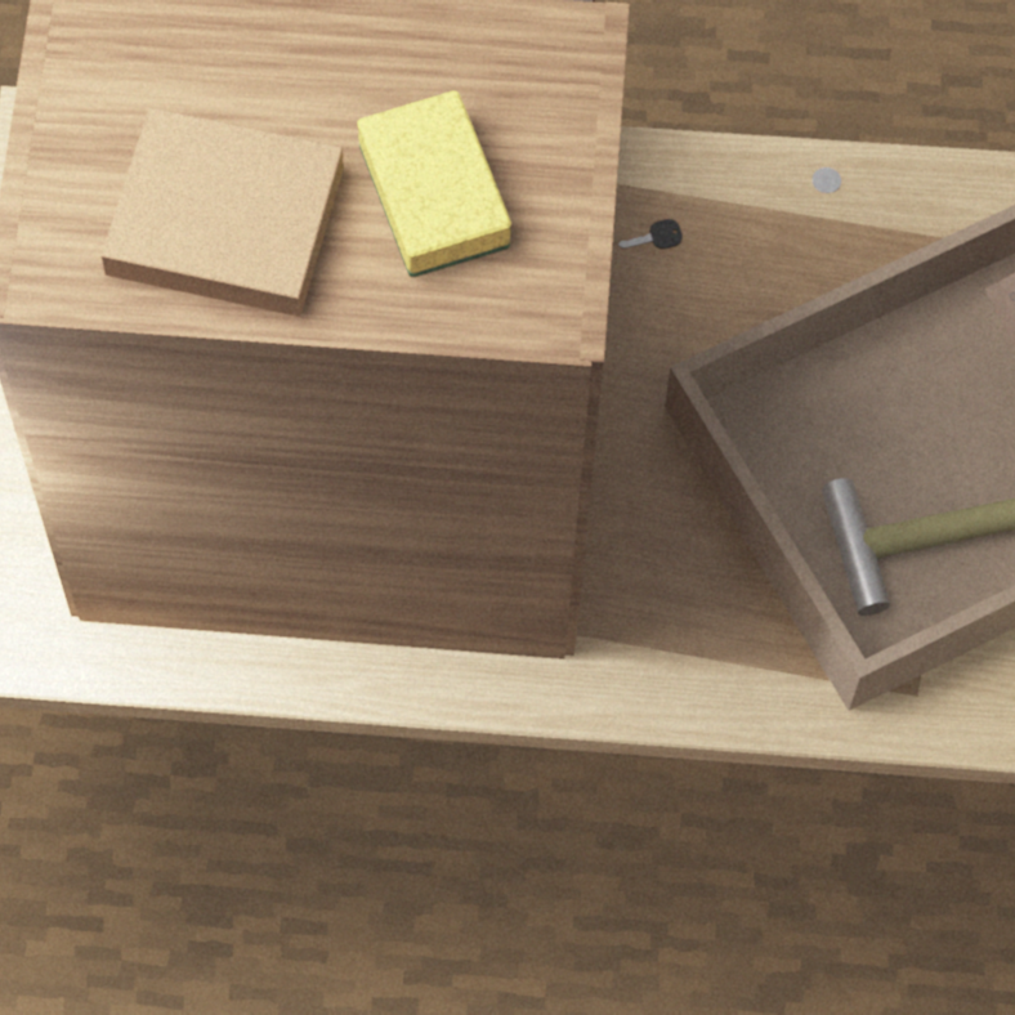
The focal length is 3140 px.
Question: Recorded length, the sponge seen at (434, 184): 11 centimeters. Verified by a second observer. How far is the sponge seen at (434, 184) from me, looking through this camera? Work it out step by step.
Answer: Real size = 11.0 cm (as stated)
Edge pixels: (405, 106), (464, 261)
Size in pixels = √((464 − 405)² + (261 − 106)²) = 166 px
Distance = focal length × real size / size in pixels = 3140 × 11.0 / 166 = 208.1 cm
